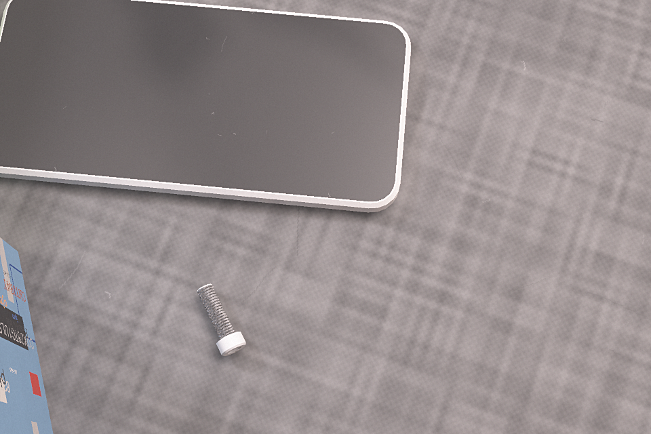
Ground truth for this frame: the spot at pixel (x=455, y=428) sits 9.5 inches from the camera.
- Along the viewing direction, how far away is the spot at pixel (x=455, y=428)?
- 9.5 inches
